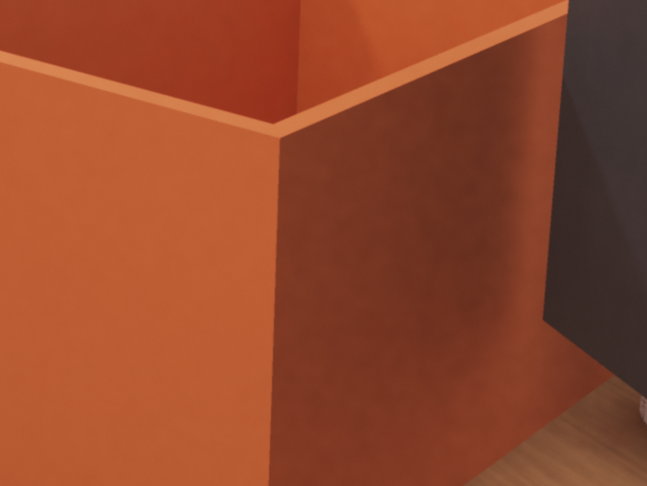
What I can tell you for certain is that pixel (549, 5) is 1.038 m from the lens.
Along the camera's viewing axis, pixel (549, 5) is 1.038 m out.
